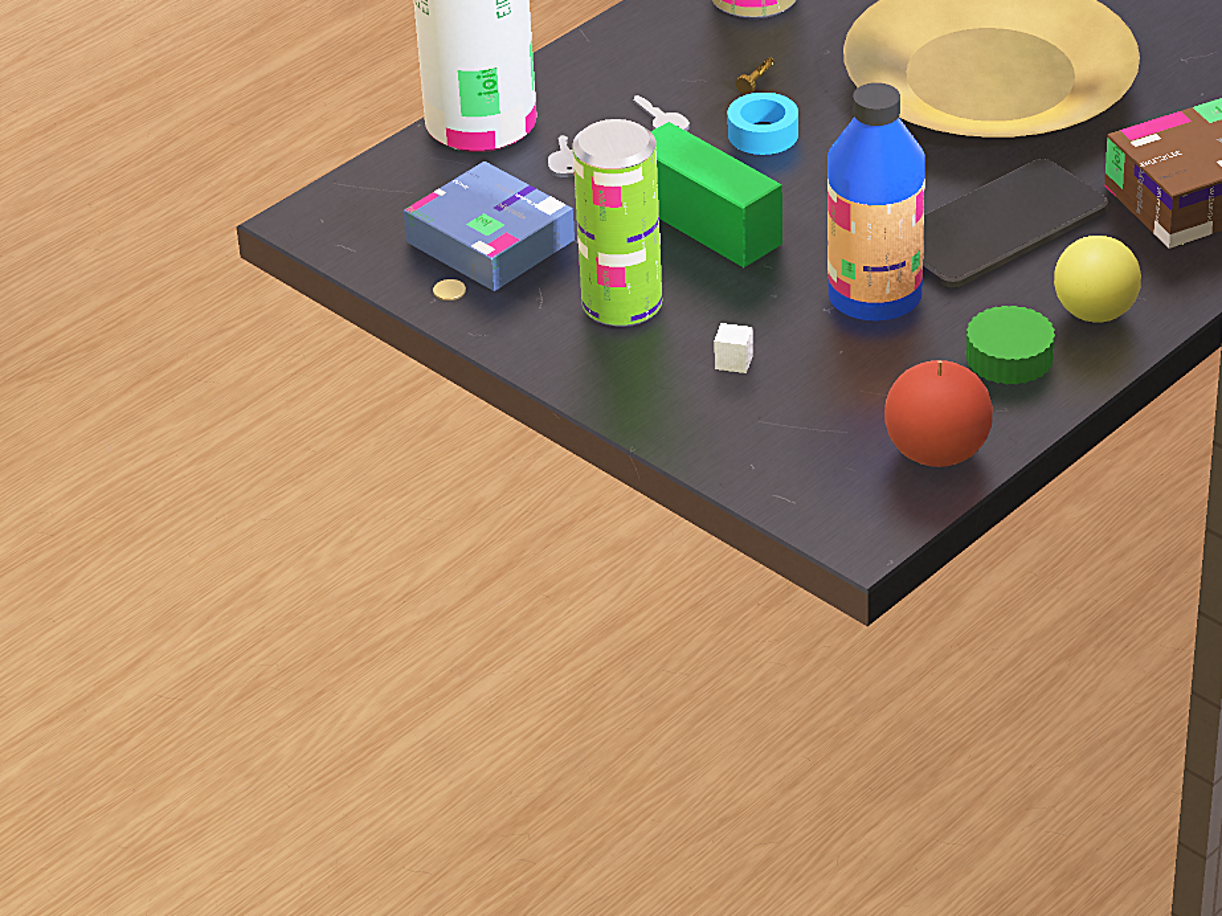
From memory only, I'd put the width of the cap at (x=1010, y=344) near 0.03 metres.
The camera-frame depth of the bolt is 2.43 metres.
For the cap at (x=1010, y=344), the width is 0.06 metres.
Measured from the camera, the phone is 2.31 metres away.
